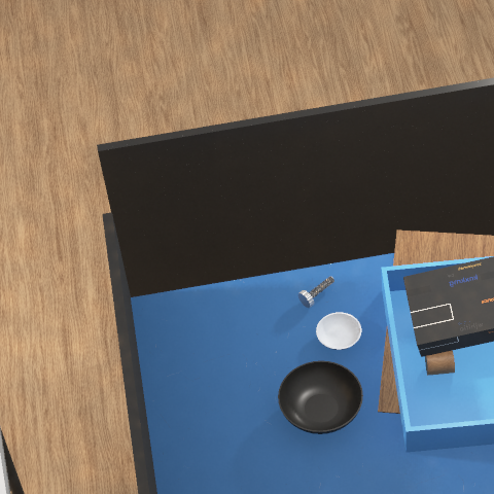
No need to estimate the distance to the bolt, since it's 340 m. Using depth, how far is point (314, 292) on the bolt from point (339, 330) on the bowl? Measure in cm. 10cm
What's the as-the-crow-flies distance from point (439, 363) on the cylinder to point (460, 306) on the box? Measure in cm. 12cm
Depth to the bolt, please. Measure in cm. That 340 m doesn't fit this picture. I'd estimate 341cm.
